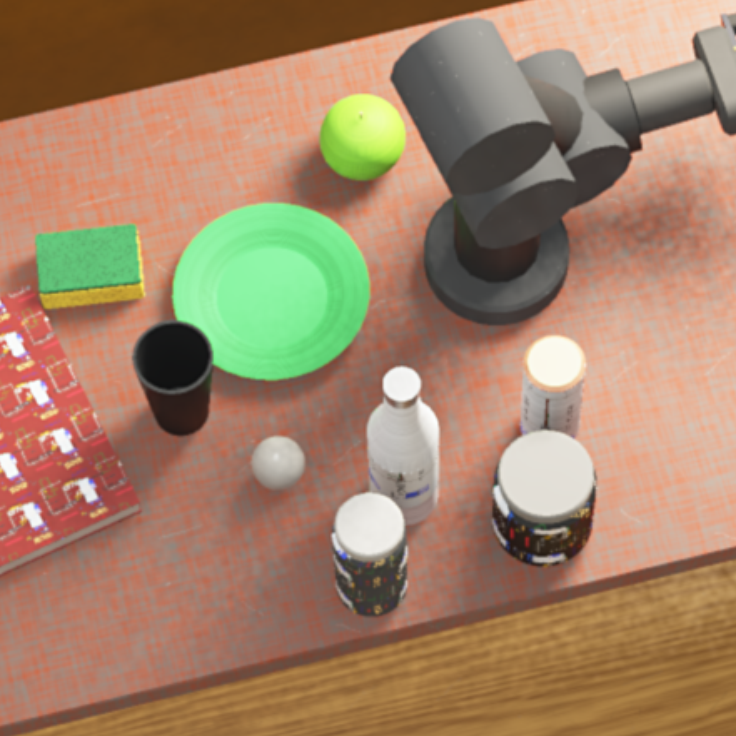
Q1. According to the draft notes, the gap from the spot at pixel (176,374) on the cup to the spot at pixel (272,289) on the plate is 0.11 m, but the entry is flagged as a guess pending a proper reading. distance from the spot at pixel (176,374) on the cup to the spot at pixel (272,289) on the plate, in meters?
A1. Approx. 0.13 meters

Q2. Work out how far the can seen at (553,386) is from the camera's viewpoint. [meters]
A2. Approx. 2.93 meters

